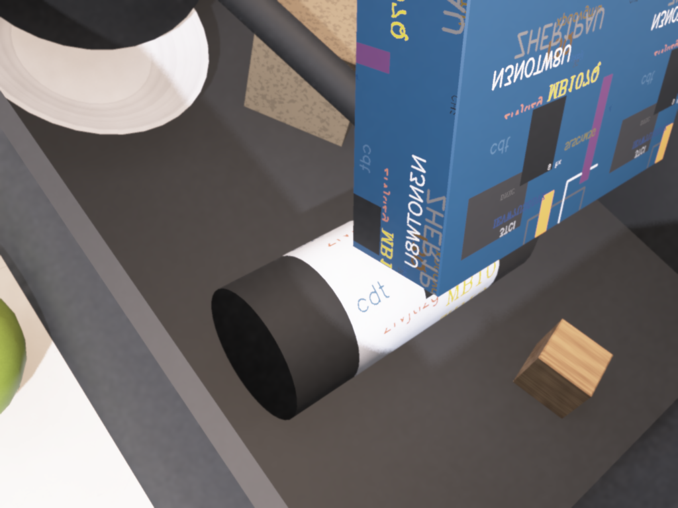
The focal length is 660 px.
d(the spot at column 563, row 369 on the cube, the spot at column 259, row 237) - 20.3 centimetres
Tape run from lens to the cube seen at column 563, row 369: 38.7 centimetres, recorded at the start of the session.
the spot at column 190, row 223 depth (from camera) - 43.1 centimetres
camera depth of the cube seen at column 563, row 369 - 38.7 centimetres
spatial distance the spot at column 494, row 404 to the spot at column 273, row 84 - 26.9 centimetres
